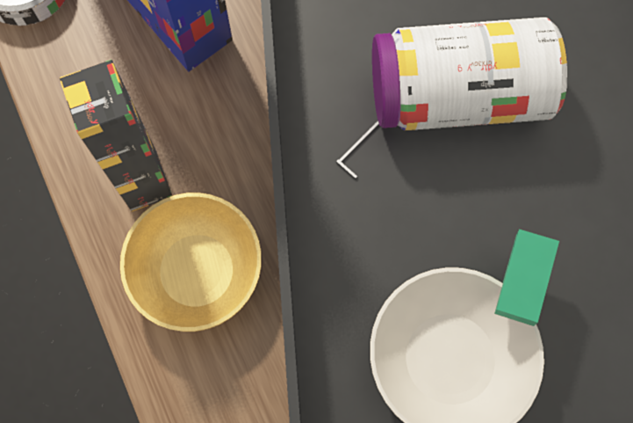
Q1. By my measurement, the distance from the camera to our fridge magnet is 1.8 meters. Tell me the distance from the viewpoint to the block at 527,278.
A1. roughly 0.685 meters

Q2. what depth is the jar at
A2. roughly 0.719 meters

